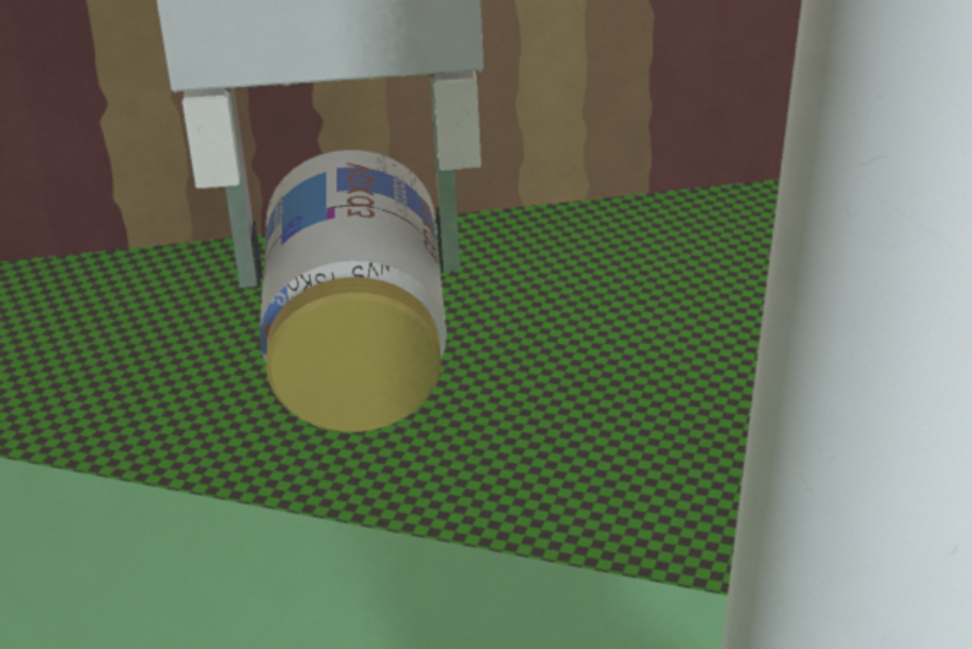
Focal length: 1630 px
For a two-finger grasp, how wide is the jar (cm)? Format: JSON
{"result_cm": 7.4}
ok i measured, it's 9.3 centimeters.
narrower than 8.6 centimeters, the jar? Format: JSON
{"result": false}
